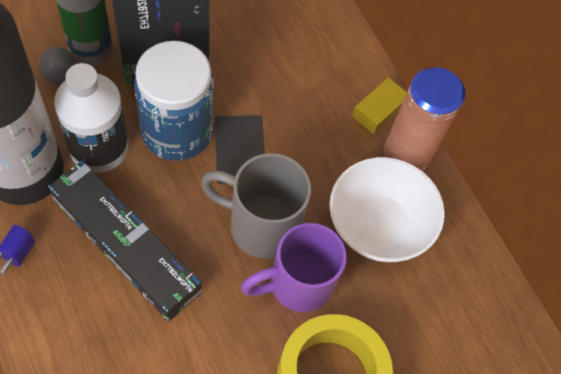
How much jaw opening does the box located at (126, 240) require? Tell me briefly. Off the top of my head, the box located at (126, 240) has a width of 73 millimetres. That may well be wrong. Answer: The physical width of the box located at (126, 240) comes out to 50 millimetres.
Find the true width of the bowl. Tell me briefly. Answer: The bowl has a width of 116 millimetres.
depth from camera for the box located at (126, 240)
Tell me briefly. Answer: The box located at (126, 240) has a depth from the camera of 795 millimetres.
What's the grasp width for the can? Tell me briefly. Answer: The can has a width of 50 millimetres.
